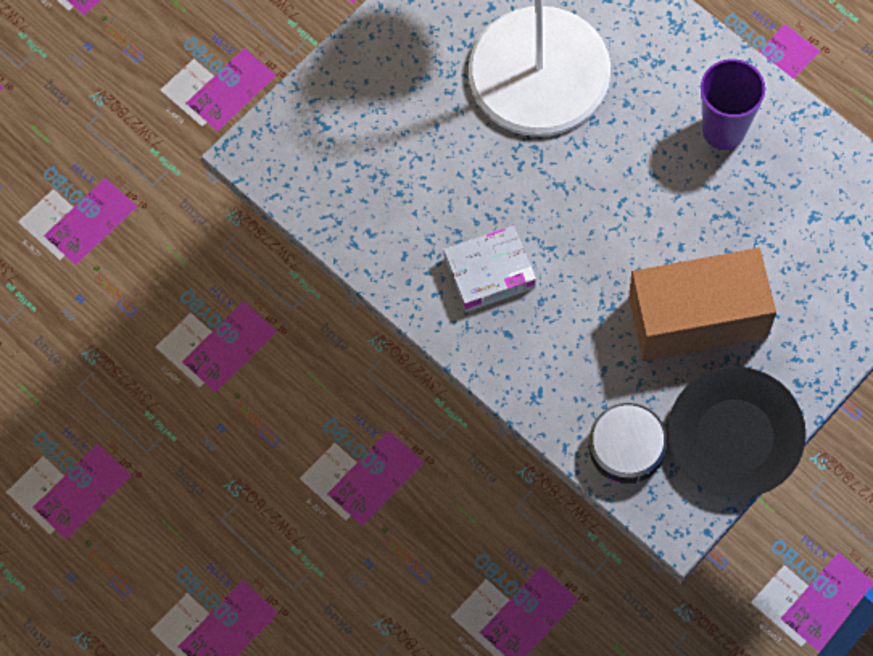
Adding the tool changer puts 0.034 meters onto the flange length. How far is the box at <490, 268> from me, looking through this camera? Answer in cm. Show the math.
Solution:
Real size ≈ 8.8 cm
Edge pixels: (452, 281), (525, 255)
Size in the image = √((525 − 452)² + (281 − 255)²) = 77 px
Focal length ≈ 1860 px
Distance = focal length × real size ÷ size in the image = 1860 × 8.8 ÷ 77 = 212.6 cm
